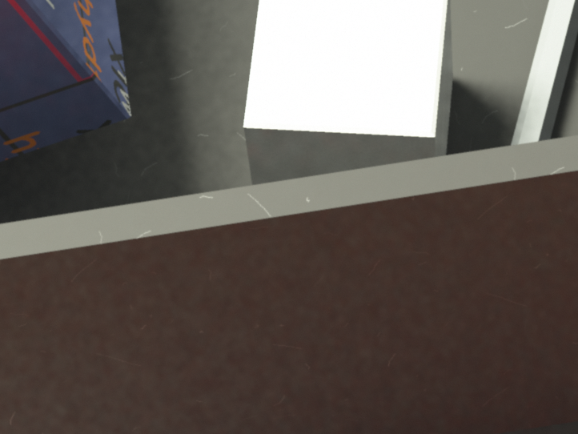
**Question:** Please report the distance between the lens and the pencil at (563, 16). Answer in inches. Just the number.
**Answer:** 32.6

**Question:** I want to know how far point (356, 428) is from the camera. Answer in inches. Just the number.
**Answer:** 30.3

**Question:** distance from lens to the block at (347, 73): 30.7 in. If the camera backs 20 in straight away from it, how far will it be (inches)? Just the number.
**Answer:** 50.7

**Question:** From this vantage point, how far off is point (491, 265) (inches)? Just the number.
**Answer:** 28

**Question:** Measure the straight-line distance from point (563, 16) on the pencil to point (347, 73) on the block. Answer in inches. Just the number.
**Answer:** 3.1

